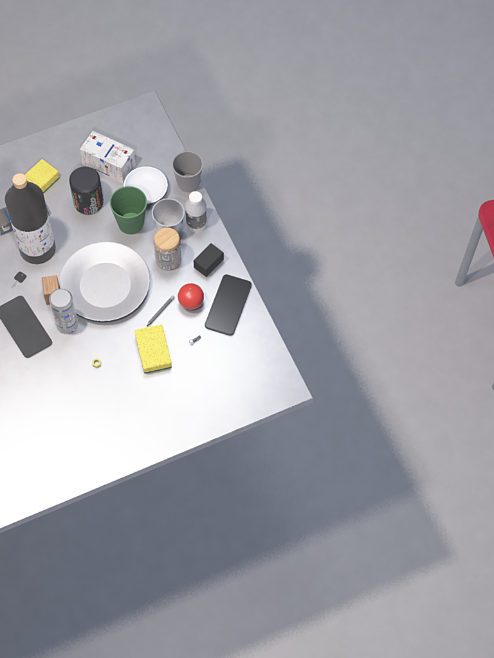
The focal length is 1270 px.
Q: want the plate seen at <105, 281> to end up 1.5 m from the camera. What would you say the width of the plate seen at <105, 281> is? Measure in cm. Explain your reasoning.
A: Depth ≈ 304.3 cm
Edges: (73, 301), (140, 257)
Size in the image = √((140 − 73)² + (301 − 257)²) = 80 px
Physical size = depth × size in the image / focal length = 304.3 × 80 / 1270 = 19.2 cm
